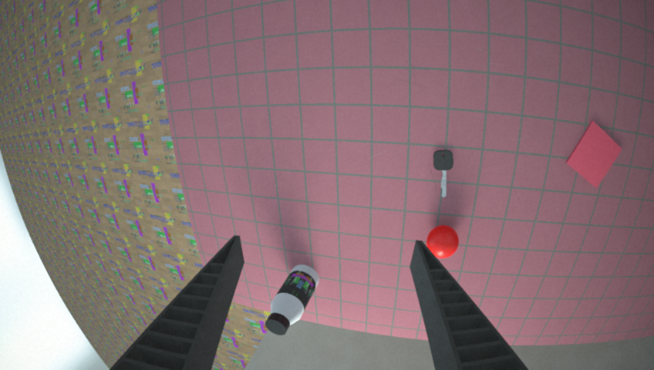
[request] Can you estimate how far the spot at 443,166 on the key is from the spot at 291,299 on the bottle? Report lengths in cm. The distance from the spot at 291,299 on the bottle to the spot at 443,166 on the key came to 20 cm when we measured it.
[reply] 20
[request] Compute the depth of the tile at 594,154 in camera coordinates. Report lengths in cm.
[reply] 20.9
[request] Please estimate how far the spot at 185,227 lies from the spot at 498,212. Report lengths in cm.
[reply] 112.5
